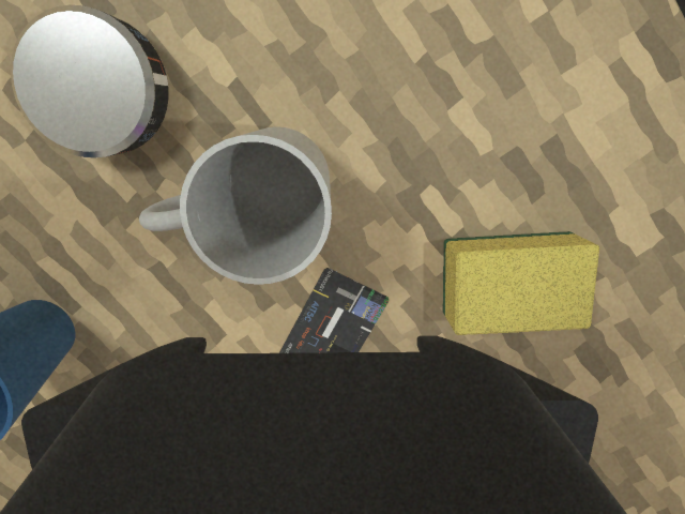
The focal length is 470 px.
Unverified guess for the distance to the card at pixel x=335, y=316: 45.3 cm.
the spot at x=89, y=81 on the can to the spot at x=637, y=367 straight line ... 43.1 cm
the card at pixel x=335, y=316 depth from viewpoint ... 35.4 cm
